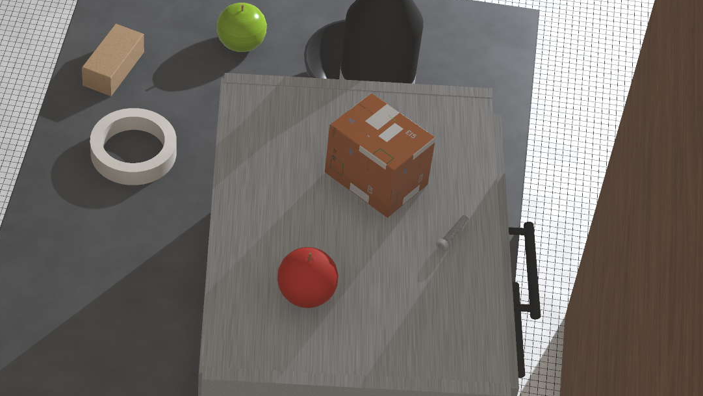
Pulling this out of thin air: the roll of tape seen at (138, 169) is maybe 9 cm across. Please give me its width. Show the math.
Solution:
Depth ≈ 214.5 cm
Edges: (90, 146), (176, 146)
Size in pixels = 176 − 90 = 86 px
Focal length ≈ 1780 px
Physical size = depth × size in pixels ÷ focal length = 214.5 × 86 ÷ 1780 = 10.4 cm
